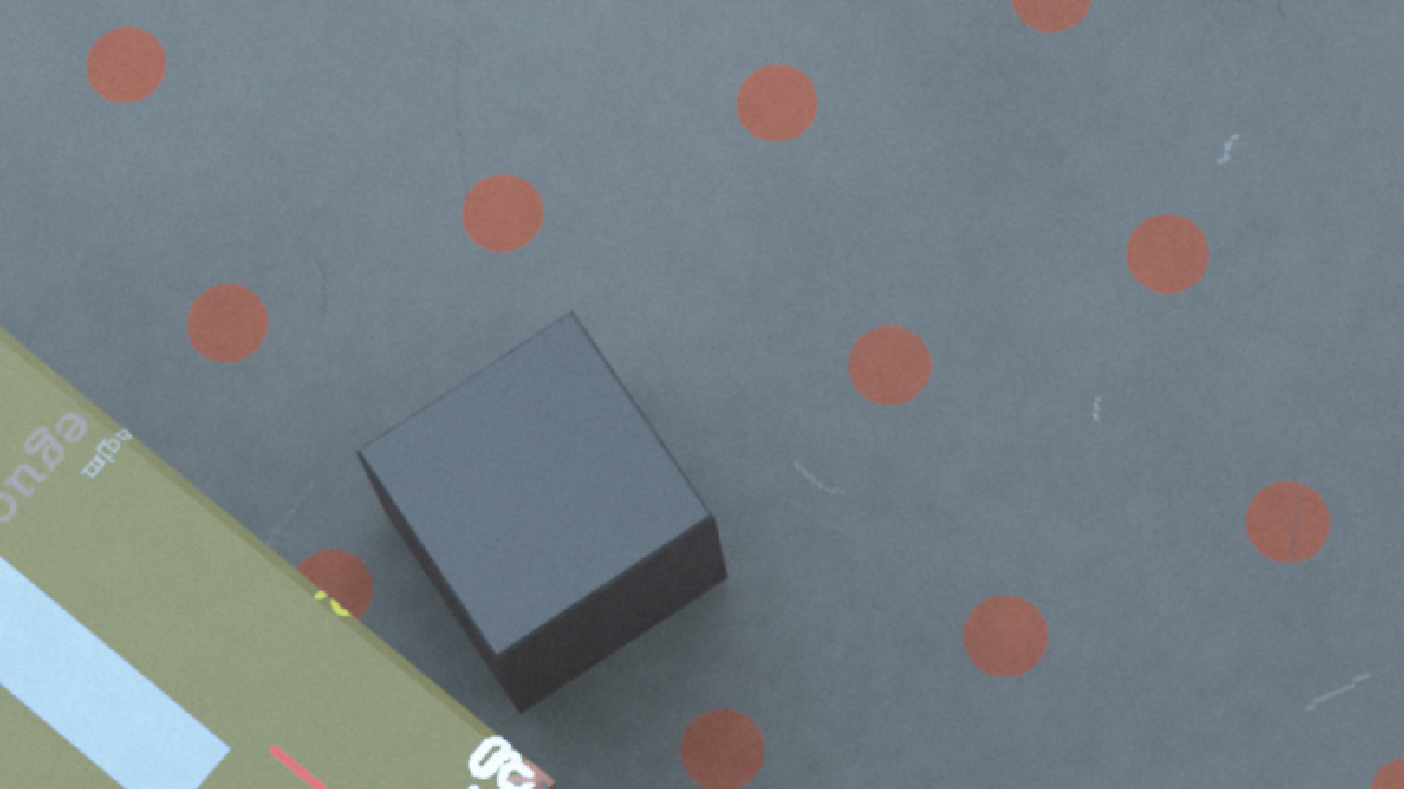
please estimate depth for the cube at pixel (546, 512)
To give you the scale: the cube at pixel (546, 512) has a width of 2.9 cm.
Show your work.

Actual span ≈ 2.9 cm (from the question)
Endpoints: (435, 585), (657, 437)
Apparent span = sqrt((657 - 435)^2 + (585 - 437)^2) = 267 px
Focal length ≈ 4660 px
Depth = focal length * actual span / apparent span = 4660 * 2.9 / 267 = 50.6 cm
